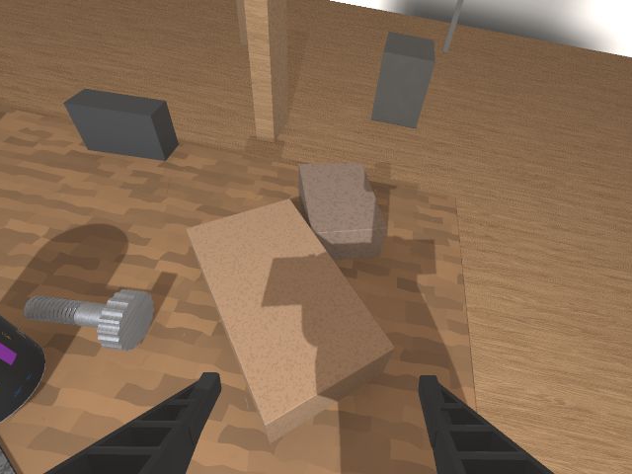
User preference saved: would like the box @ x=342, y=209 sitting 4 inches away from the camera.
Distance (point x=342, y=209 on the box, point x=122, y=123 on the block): 12 inches
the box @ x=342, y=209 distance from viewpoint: 14 inches
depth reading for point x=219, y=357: 12 inches
